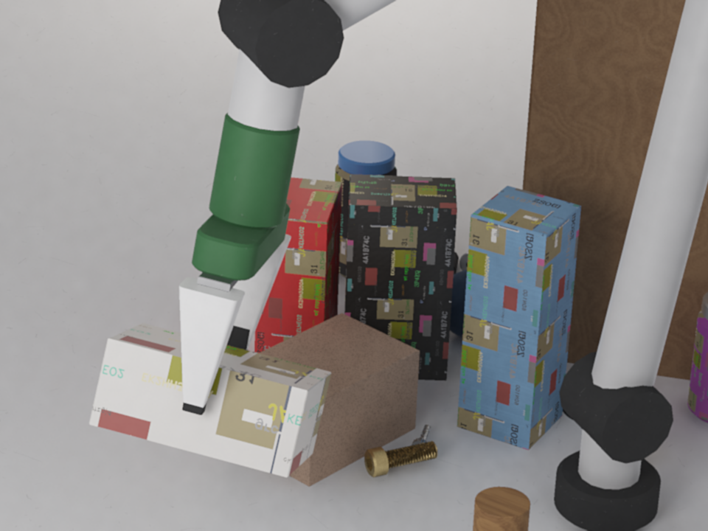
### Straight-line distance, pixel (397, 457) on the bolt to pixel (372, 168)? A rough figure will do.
about 36 cm

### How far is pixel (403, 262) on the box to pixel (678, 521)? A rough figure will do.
about 34 cm

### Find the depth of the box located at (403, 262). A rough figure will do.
about 205 cm

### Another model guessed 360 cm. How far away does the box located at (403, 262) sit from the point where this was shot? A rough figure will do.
about 205 cm

